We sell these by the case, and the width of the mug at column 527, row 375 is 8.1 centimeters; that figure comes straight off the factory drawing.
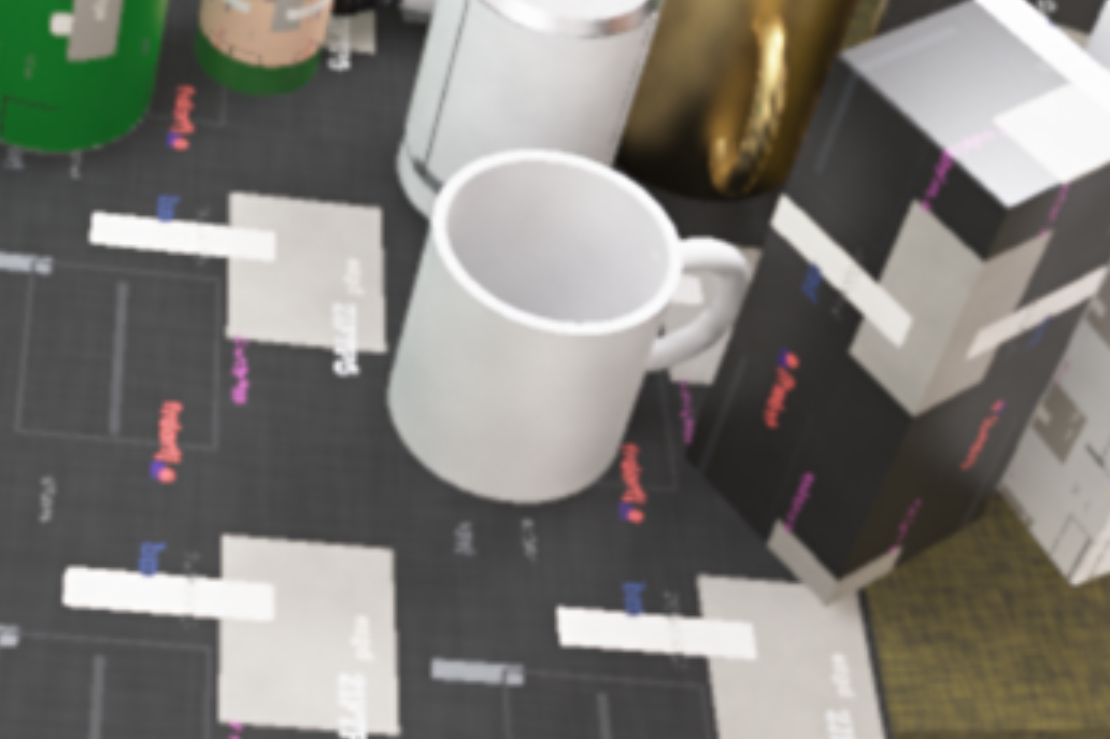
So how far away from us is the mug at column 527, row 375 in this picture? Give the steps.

True size = 8.1 cm (your figure)
Endpoints: (424, 257), (635, 394)
Size in pixels = √((635 - 424)² + (394 - 257)²) = 252 px
Focal length ≈ 2740 px
Distance = focal length × true size / size in pixels = 2740 × 8.1 / 252 = 88.1 cm
